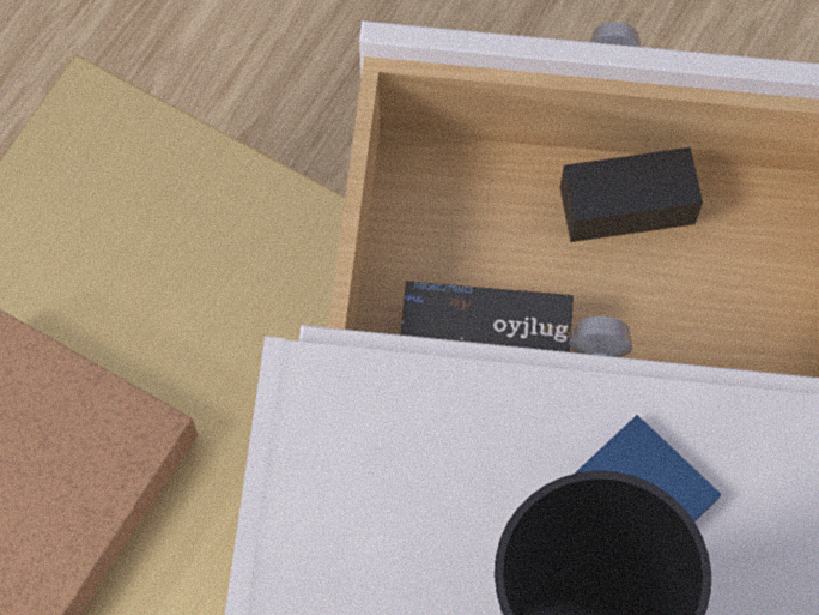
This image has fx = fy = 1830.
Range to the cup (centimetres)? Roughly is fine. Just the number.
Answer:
71
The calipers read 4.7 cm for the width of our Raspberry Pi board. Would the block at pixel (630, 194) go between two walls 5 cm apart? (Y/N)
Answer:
Y
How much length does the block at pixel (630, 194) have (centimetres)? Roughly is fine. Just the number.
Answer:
7
